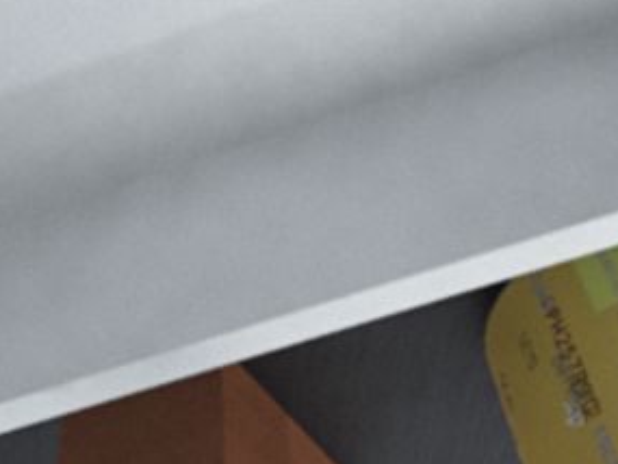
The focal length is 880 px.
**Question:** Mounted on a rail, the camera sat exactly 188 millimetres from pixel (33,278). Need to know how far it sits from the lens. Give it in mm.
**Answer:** 188 millimetres

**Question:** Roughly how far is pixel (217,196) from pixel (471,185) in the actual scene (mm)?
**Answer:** 54 millimetres

